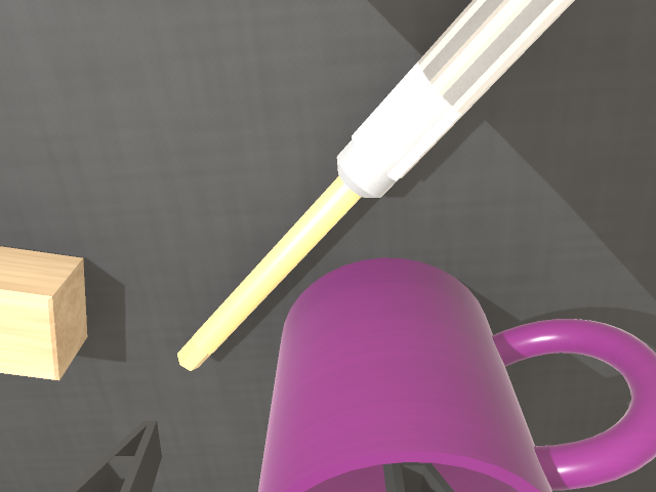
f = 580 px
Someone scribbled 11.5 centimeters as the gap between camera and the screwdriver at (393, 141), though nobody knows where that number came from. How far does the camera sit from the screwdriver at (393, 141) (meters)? approx. 0.144 meters
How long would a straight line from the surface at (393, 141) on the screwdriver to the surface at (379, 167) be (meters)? approx. 0.008 meters
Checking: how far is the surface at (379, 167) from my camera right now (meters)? approx. 0.148 meters
